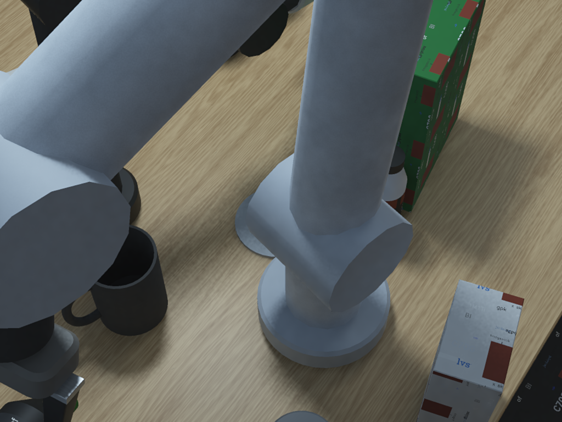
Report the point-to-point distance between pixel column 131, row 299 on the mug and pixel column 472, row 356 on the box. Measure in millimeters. 347 mm
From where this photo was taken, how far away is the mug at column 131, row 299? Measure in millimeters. 910 mm
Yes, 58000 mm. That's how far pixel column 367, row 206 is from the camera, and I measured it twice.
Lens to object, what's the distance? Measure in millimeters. It looks closer to 777 mm, so I'd double-check that 58000 mm.
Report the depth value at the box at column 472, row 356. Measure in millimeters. 767 mm
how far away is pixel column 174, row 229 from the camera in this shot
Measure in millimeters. 1050 mm
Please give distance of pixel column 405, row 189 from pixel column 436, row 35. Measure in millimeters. 195 mm
